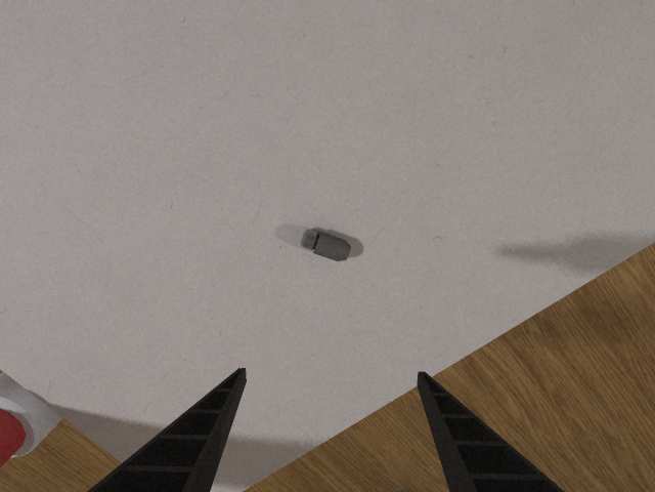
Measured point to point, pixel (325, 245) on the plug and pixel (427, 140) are 0.12 metres apart.
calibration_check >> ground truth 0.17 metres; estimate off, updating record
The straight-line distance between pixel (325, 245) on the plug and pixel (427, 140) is 0.17 metres.
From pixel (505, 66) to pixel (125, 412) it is 0.71 metres.
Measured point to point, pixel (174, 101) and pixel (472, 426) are 0.42 metres apart.
